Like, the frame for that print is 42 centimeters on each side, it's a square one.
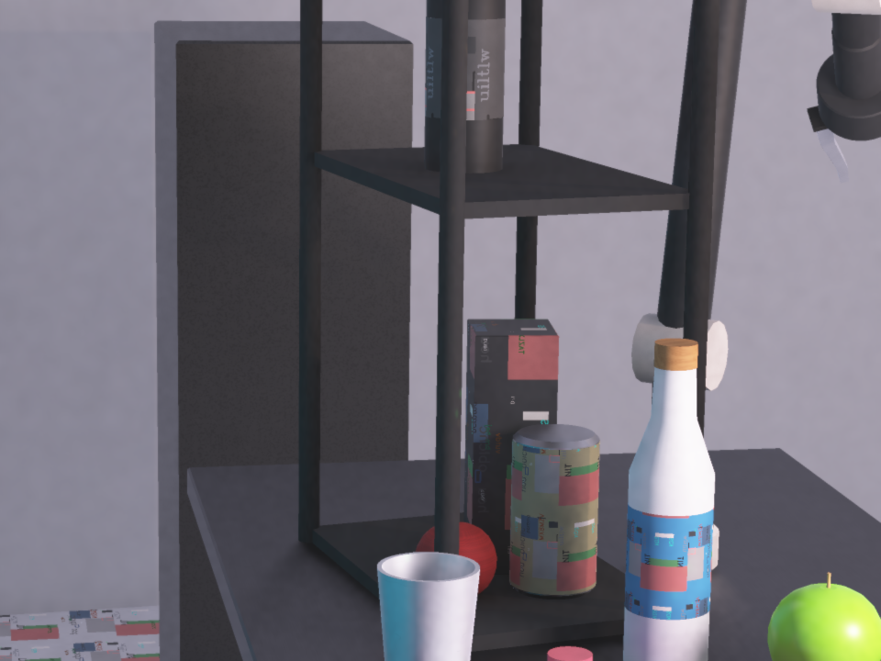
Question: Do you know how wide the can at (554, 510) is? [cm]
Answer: 6

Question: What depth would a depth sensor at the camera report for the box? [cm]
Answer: 182

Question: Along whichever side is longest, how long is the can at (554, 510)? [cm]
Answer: 13

